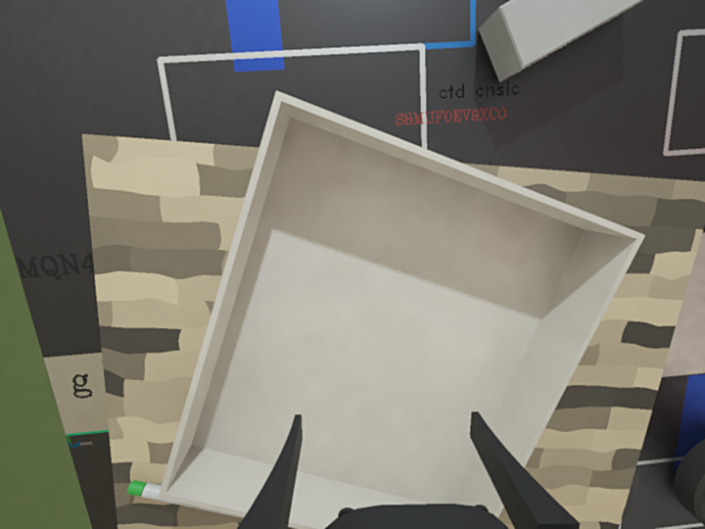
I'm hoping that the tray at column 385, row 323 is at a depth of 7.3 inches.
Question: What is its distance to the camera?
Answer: 10.2 inches

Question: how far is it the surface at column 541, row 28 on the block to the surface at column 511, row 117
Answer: 2 inches

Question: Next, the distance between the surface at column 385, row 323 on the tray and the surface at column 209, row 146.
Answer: 6.7 inches

